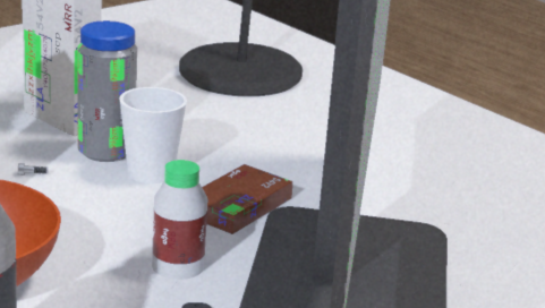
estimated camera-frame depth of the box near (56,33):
128.8cm
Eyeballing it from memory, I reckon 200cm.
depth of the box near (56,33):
128.8cm
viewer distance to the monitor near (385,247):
111.8cm
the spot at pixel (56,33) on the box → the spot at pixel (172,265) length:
35.5cm
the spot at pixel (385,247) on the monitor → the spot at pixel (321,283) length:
9.5cm
